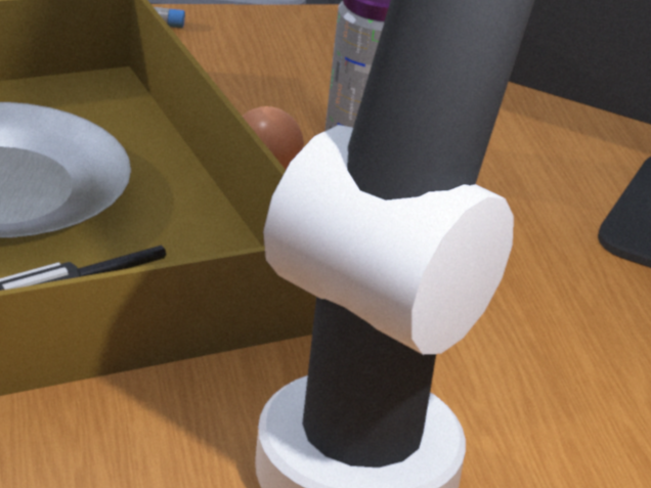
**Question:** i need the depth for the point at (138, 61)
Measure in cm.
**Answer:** The camera is separated from the point at (138, 61) by 137.6 centimetres.

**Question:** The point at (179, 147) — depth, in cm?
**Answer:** The camera sees the point at (179, 147) at a depth of 129.2 centimetres.

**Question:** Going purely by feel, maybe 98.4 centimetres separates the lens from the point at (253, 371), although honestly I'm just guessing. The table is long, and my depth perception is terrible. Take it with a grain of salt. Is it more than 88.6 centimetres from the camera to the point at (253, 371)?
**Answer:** Yes

